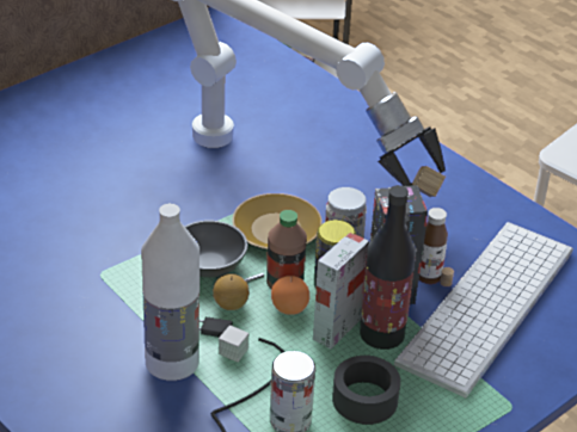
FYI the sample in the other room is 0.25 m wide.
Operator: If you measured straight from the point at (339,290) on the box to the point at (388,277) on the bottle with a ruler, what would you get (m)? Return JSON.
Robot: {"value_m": 0.08}
